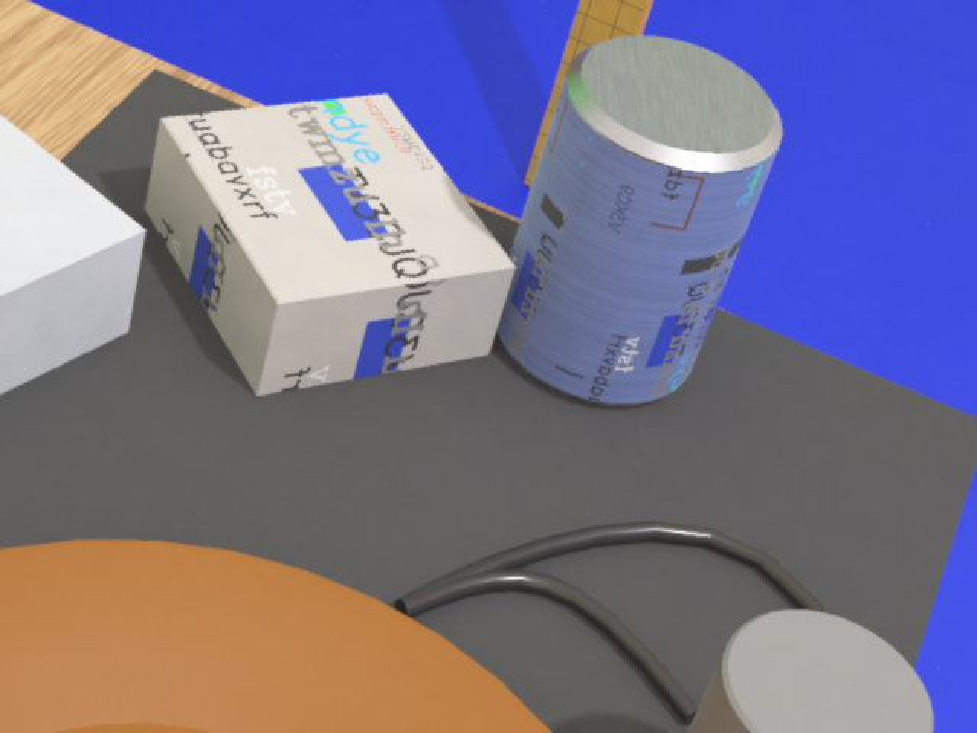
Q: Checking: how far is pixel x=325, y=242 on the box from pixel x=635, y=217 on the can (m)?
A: 0.104 m
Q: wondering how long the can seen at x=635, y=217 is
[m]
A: 0.126 m
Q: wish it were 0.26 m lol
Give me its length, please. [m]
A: 0.126 m
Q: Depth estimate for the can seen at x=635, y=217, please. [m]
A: 0.718 m
